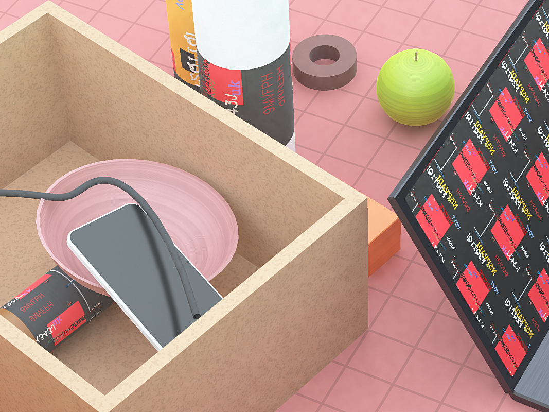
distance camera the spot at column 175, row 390 1.34 m.
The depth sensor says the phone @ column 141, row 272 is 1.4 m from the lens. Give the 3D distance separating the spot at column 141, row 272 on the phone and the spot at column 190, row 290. 0.06 m.
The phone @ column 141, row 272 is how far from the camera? 1.4 m.
